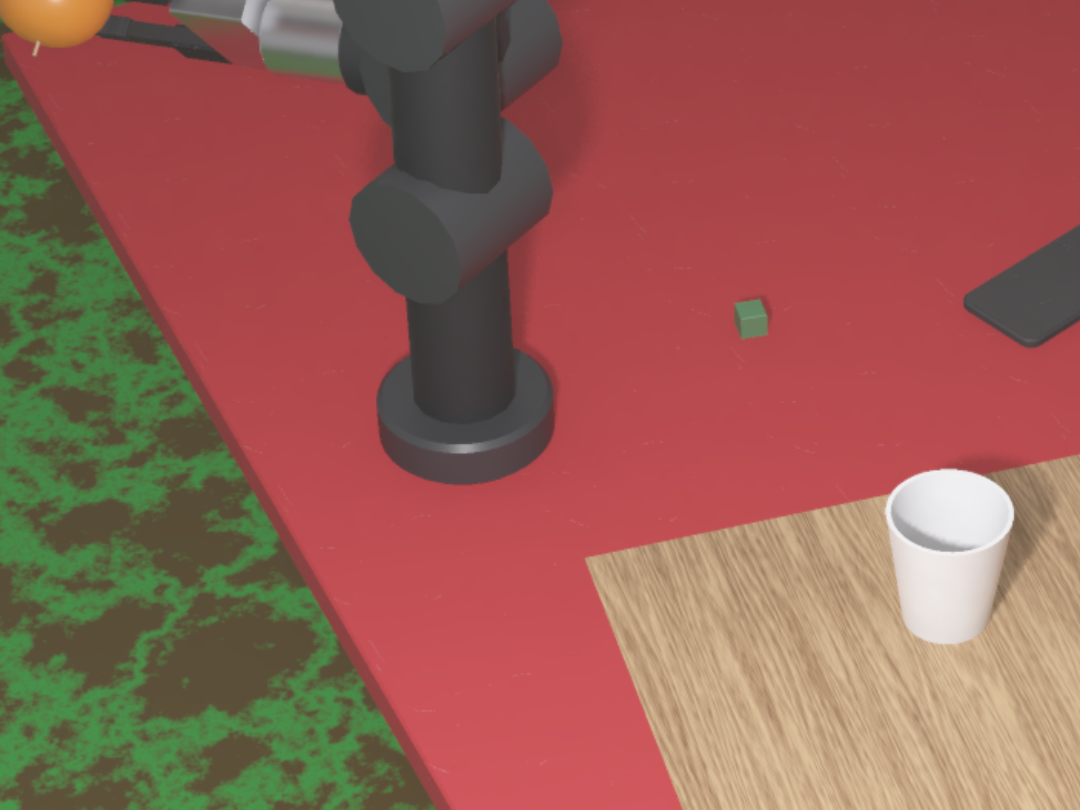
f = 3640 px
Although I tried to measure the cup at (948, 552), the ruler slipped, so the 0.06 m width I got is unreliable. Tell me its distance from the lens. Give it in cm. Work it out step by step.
Physical span ≈ 6.8 cm
Endpoints: (893, 556), (1003, 556)
Span in the image = 1003 - 893 = 110 px
Depth = focal length * physical span / span in the image = 3640 * 6.8 / 110 = 225.0 cm
